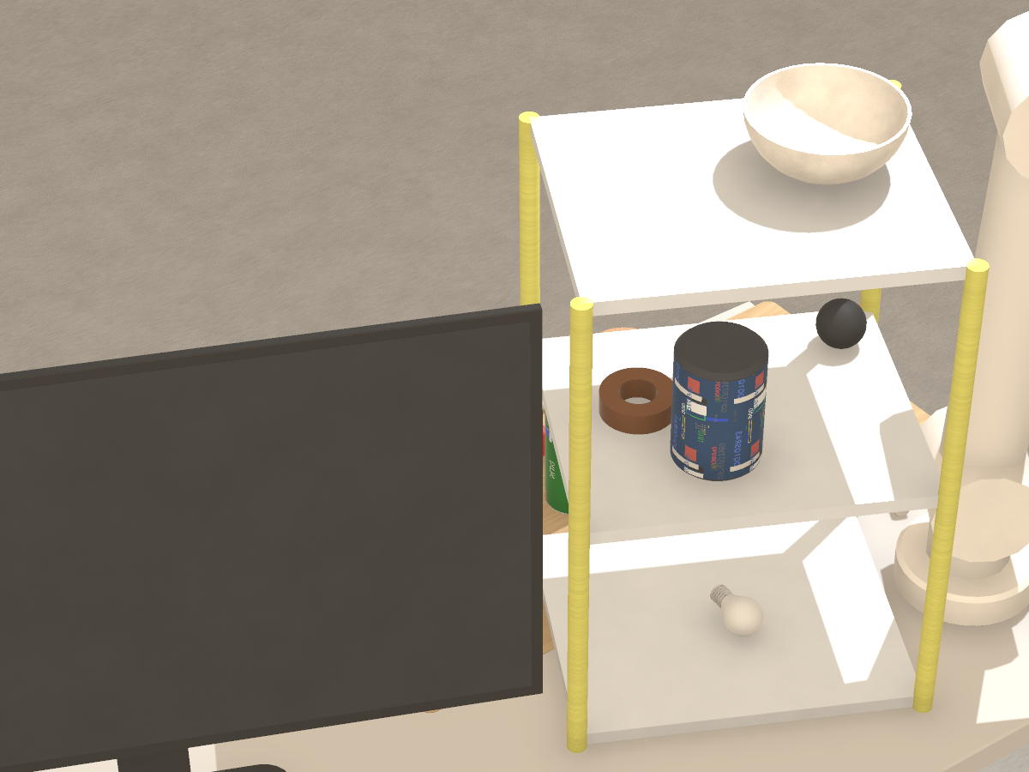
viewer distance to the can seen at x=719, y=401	207 centimeters
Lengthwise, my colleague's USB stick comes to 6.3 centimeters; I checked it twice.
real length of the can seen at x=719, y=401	13 centimeters
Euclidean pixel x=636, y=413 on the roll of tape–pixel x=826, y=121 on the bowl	28 centimeters
